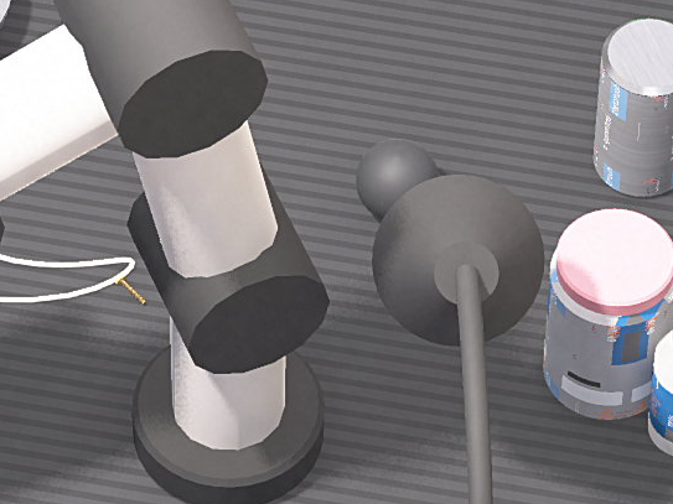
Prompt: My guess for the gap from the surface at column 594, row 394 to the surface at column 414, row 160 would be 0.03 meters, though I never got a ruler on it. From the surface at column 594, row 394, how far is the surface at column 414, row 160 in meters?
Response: 0.21 meters

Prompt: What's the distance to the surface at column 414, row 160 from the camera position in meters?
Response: 3.9 meters

